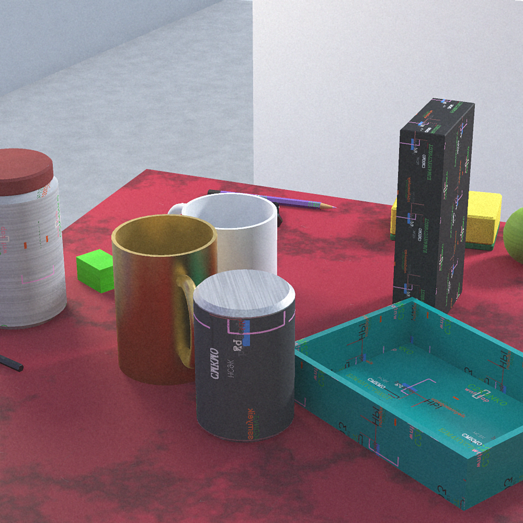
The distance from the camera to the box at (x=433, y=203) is 106cm.
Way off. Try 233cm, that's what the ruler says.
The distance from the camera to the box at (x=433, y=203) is 233cm.
